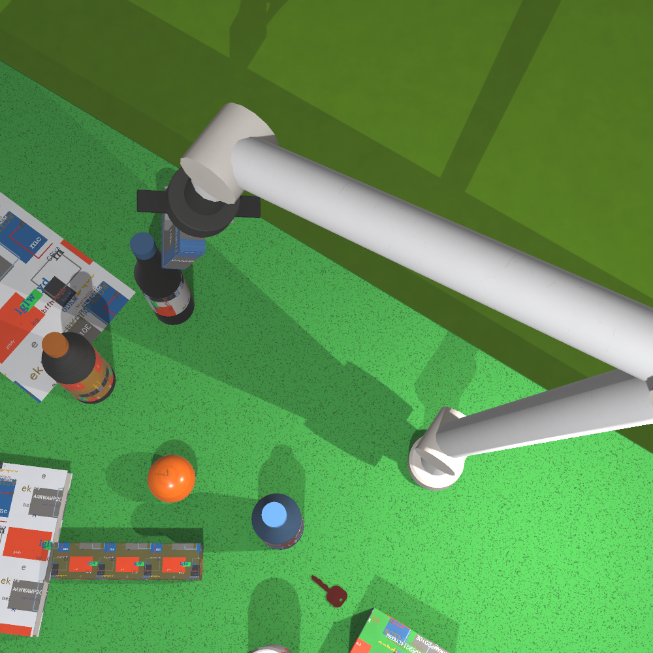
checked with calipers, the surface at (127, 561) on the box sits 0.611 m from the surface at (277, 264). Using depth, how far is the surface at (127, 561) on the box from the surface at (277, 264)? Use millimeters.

611 millimeters.

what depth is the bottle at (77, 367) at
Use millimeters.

Around 1495 millimeters.

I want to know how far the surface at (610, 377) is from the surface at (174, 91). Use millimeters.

Around 2734 millimeters.

